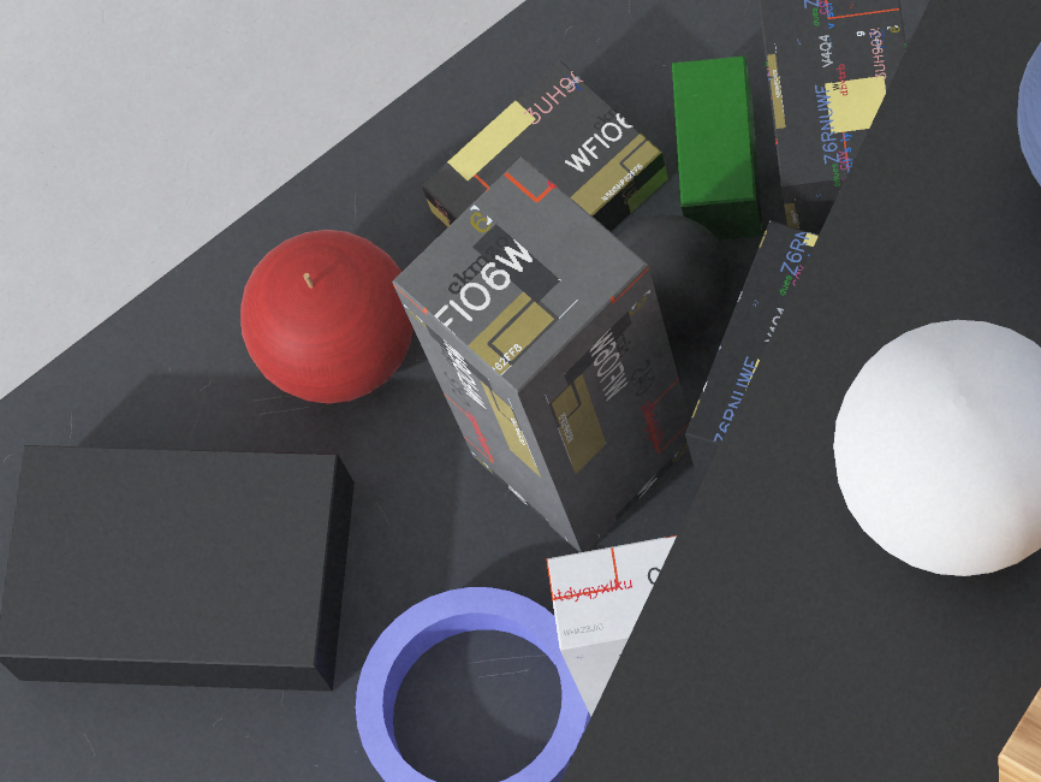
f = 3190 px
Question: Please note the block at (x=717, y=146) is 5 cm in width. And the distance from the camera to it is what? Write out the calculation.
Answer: Actual size ~ 5.0 cm, as given
Endpoints: (678, 151), (755, 146)
Apparent size = sqrt((755 - 678)**2 + (151 - 146)**2) = 77 px
Depth = focal length * actual size / apparent size = 3190 * 5.0 / 77 = 207.1 cm
